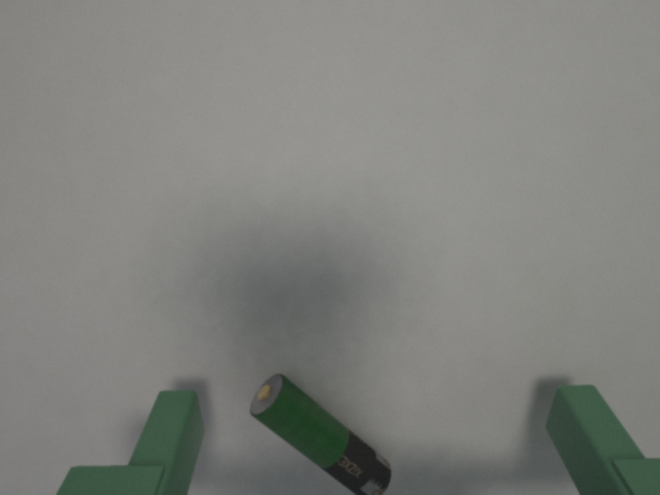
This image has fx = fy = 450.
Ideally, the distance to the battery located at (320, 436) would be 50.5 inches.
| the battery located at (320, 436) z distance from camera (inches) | 5.2 |
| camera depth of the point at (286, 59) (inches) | 3.8 |
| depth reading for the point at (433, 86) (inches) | 3.9 |
